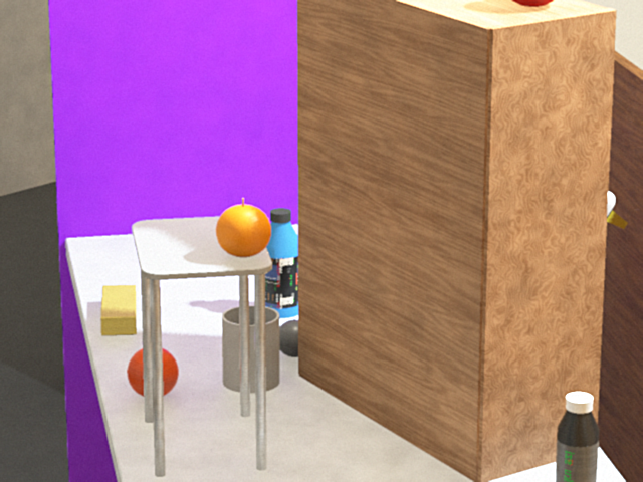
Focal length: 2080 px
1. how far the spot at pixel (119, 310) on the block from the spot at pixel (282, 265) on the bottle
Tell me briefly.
Straight line: 0.24 m.
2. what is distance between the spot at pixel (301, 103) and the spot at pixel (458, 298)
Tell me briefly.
About 0.37 m.
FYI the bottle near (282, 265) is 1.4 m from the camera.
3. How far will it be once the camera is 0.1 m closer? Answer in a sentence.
Going by the figure you gave, it's 1.3 m.
